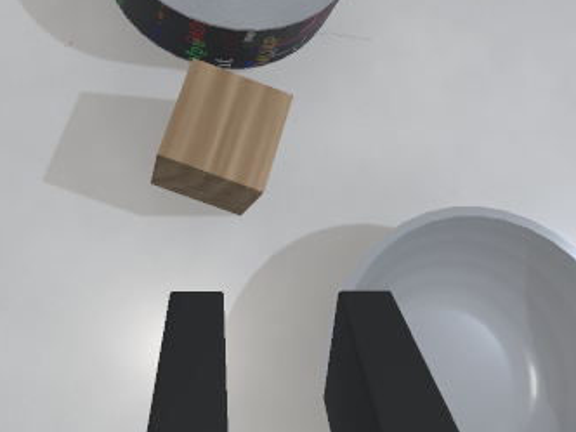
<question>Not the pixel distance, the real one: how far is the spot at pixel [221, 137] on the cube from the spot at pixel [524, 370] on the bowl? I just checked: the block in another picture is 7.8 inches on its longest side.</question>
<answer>5 inches</answer>
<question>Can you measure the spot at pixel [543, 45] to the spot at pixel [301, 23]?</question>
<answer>4.5 inches</answer>
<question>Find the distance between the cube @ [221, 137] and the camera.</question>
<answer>6.4 inches</answer>
